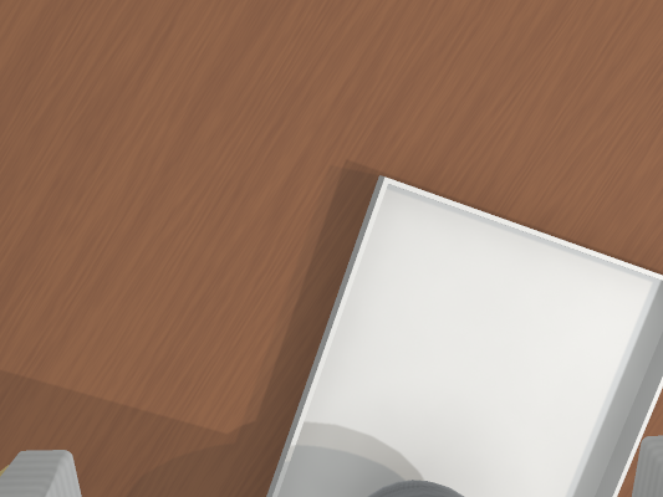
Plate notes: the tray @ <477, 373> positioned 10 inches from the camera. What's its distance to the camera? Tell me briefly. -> Using the given value, 10 inches.
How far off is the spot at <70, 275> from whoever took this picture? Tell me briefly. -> Depth: 9.3 inches.
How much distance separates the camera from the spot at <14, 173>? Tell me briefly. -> 9 inches from the camera.
